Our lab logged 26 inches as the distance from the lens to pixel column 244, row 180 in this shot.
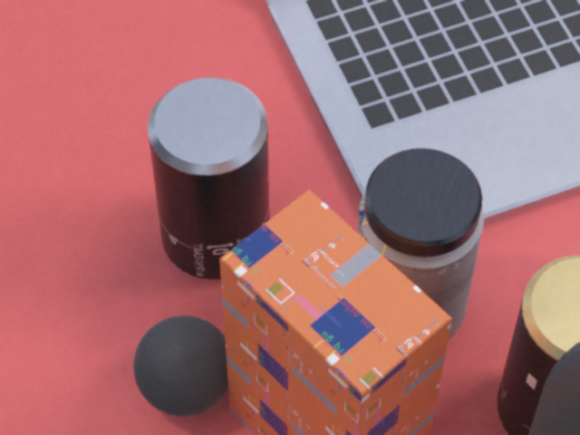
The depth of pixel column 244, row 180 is 26 inches.
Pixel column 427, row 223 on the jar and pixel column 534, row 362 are 2.7 inches apart.
